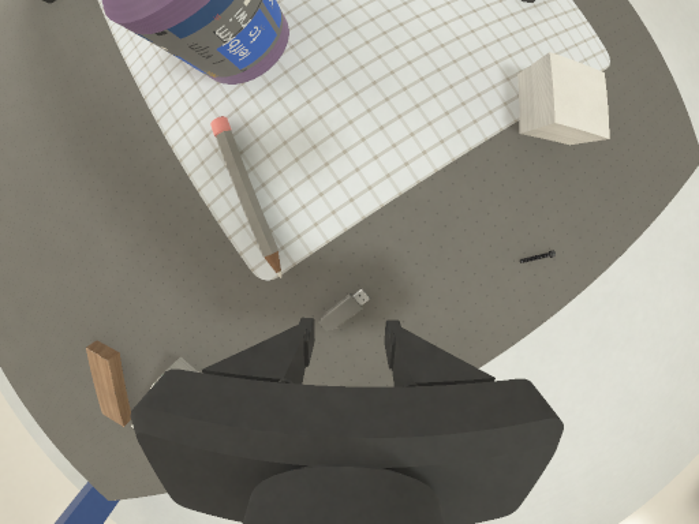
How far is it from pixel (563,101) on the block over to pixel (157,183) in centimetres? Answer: approx. 24.3 centimeters
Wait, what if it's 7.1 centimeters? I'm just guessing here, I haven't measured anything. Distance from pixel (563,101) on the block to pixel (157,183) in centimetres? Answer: approx. 24.3 centimeters
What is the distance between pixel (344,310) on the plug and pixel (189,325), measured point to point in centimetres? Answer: approx. 11.5 centimeters
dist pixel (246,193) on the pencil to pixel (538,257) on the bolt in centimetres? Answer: approx. 17.8 centimeters
